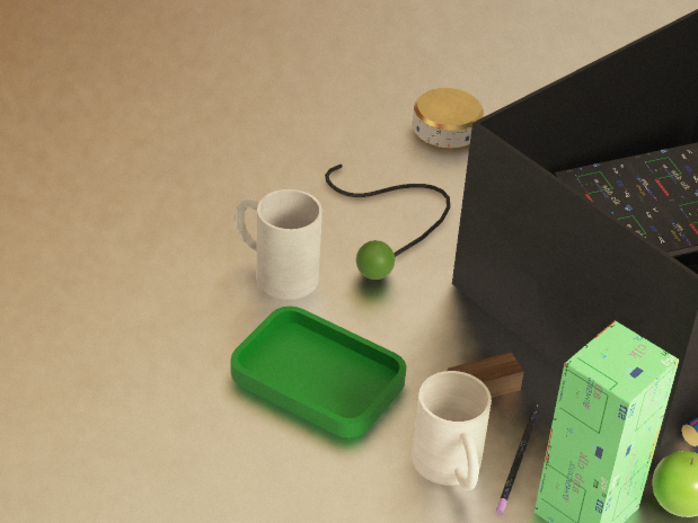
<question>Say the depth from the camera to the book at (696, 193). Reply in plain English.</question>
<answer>Along the camera's viewing axis, the book at (696, 193) is 5.4ft out.</answer>
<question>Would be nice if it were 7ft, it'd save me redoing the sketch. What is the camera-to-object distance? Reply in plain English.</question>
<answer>The distance between the lens and the book at (696, 193) is 5.4ft.</answer>
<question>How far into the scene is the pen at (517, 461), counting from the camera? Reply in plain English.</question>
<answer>The distance between the lens and the pen at (517, 461) is 5ft.</answer>
